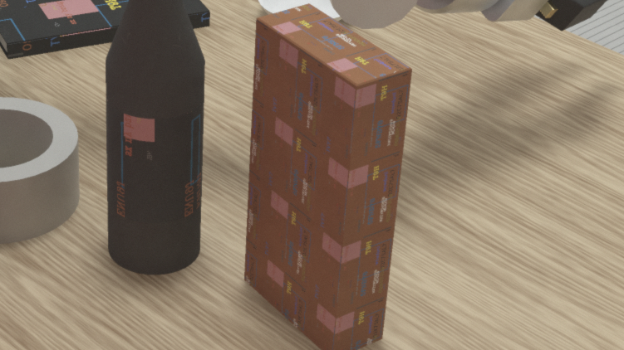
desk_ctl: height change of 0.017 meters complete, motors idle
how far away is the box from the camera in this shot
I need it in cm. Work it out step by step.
Physical size ≈ 19.6 cm
Edges: (319, 348), (335, 20)
Size in pixels = sqrt((335 - 319)^2 + (348 - 20)^2) = 328 px
Focal length ≈ 1450 px
Distance = focal length * physical size / size in pixels = 1450 * 19.6 / 328 = 86.6 cm
